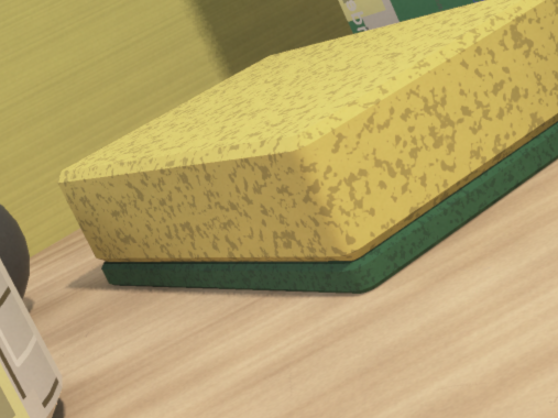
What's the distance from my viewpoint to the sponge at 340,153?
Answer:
around 225 mm
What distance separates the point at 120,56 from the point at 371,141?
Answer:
around 203 mm
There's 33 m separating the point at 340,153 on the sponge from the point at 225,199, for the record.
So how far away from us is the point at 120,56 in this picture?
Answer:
around 417 mm
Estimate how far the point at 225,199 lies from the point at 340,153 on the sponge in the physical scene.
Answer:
It looks closer to 33 mm, so I'd double-check that 33 m.
